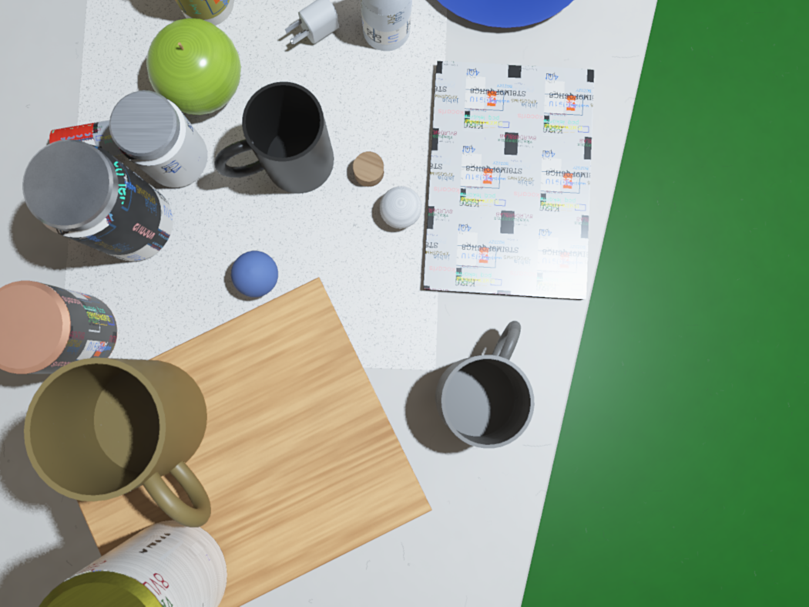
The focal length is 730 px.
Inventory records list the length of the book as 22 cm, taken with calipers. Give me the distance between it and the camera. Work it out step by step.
Physical span ≈ 22.0 cm (given)
Edges: (504, 295), (517, 65)
Apparent span = sqrt((517 - 504)^2 + (295 - 65)^2) = 230 px
Distance from the camera = focal length * physical span / apparent span = 730 * 22.0 / 230 = 69.8 cm
